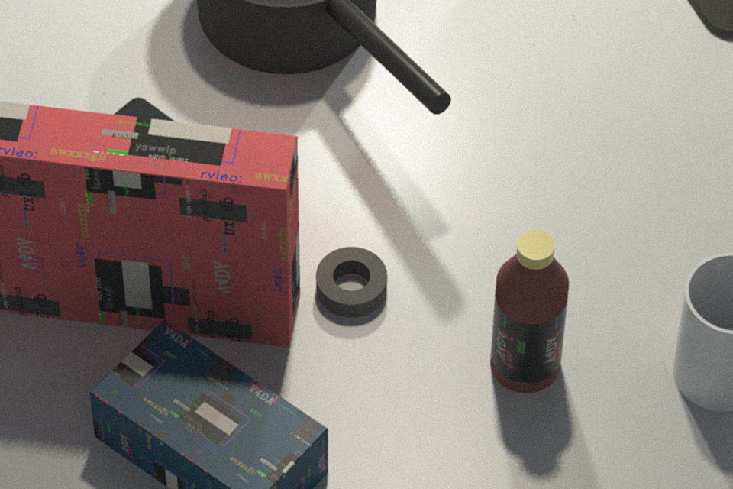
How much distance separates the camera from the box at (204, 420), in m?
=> 2.38 m
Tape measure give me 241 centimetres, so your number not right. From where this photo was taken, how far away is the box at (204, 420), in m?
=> 2.41 m
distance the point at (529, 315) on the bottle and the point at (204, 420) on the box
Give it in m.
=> 0.28 m
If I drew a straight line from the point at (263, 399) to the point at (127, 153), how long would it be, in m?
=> 0.23 m
